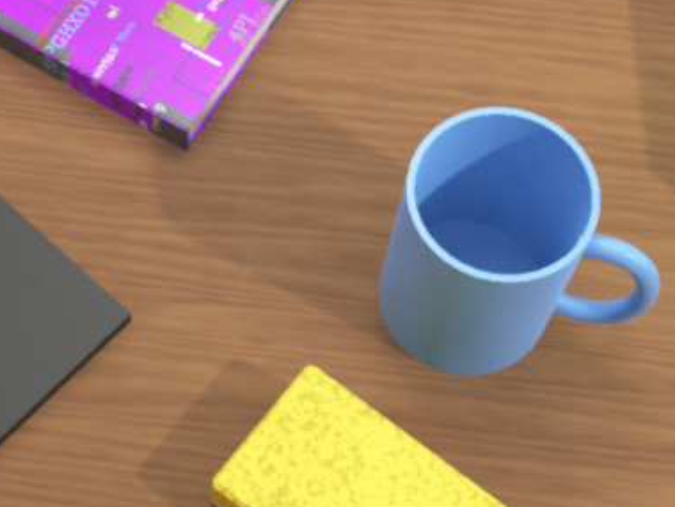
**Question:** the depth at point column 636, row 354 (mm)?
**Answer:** 829 millimetres

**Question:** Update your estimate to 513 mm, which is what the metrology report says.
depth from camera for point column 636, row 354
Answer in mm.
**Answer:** 513 millimetres

